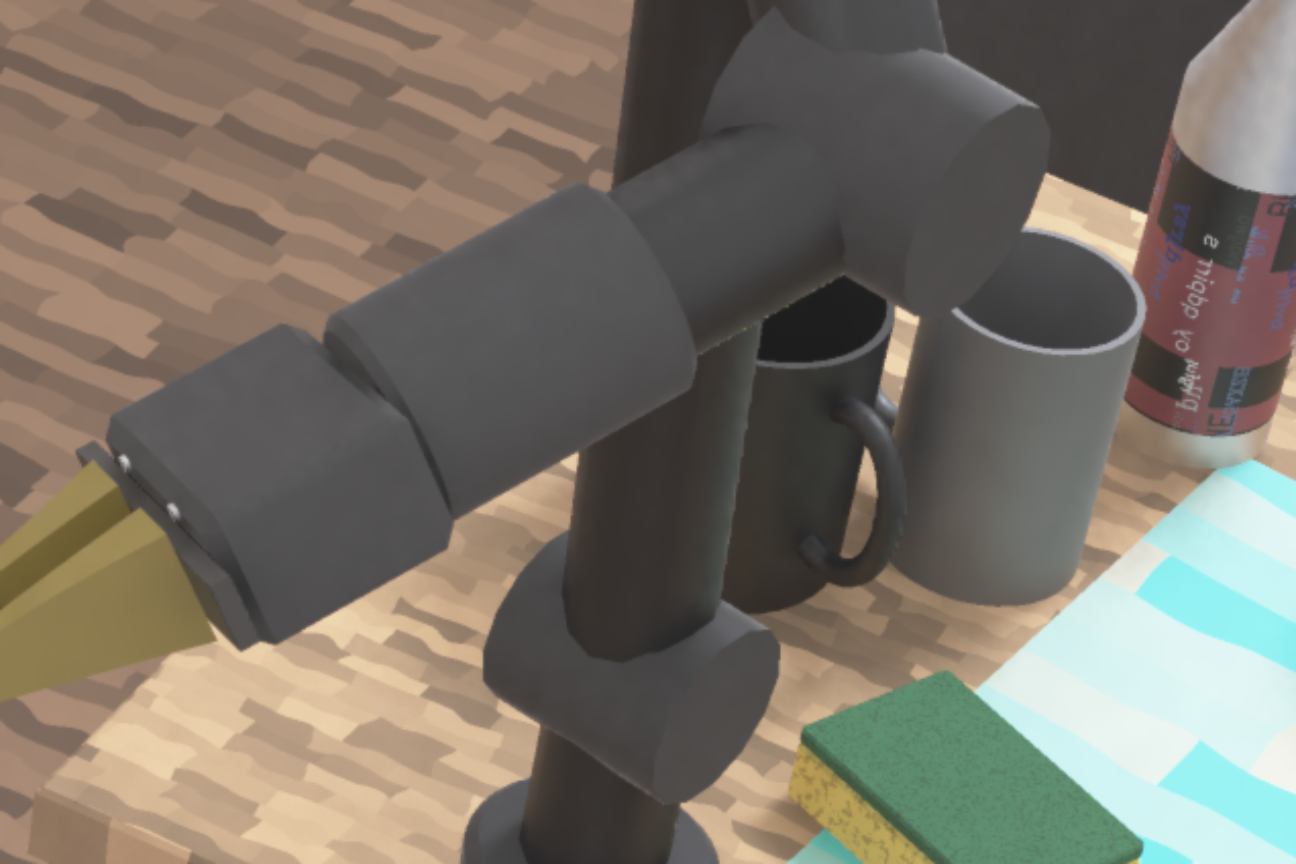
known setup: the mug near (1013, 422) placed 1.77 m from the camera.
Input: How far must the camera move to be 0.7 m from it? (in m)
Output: 1.07
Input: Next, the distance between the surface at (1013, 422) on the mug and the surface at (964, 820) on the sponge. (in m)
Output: 0.16
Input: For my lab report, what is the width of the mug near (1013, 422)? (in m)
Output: 0.07
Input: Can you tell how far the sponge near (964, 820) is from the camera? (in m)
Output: 1.68
